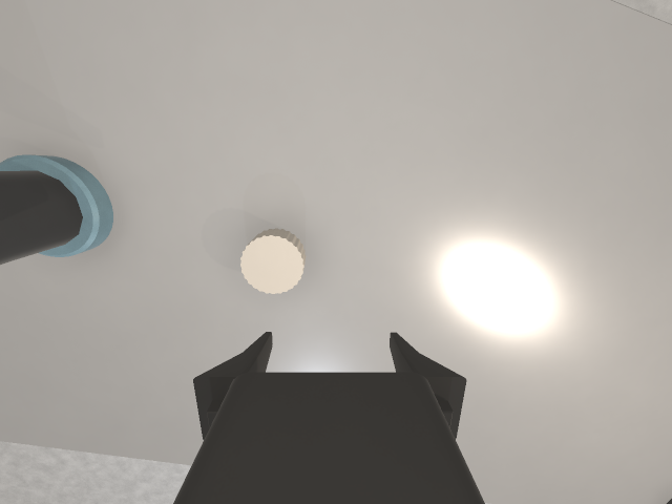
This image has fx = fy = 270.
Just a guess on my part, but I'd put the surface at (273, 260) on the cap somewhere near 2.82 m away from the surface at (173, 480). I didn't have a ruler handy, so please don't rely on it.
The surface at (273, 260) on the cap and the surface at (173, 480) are 1.908 m apart.
